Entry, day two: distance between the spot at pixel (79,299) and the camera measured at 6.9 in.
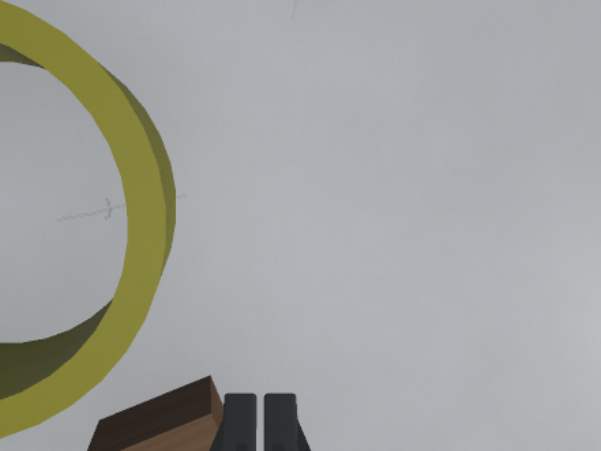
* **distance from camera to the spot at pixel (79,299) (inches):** 6.9
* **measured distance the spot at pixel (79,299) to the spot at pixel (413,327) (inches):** 3.7
